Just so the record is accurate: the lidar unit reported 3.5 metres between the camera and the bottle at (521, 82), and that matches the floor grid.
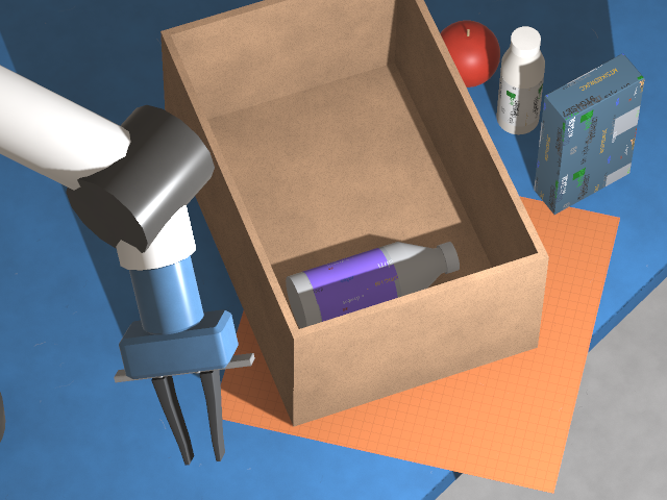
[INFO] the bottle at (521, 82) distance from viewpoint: 3.5 metres
